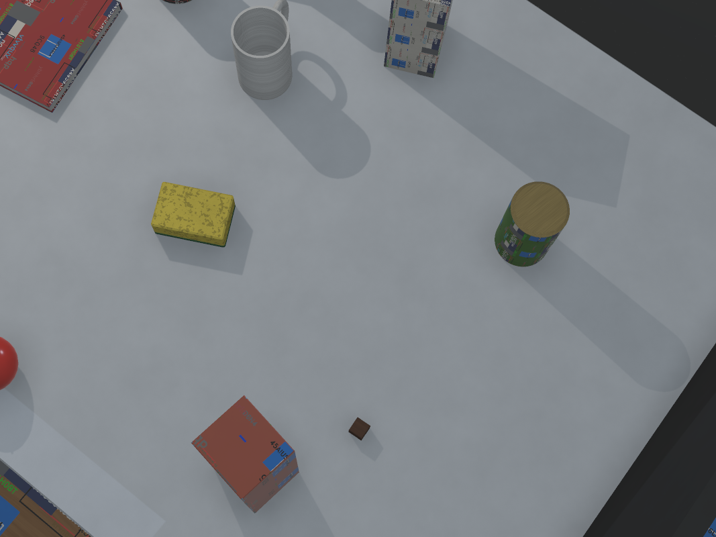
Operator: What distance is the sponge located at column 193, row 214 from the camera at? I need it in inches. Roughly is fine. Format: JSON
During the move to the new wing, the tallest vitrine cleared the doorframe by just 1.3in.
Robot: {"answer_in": 49}
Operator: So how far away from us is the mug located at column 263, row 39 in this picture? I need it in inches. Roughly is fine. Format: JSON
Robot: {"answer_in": 52}
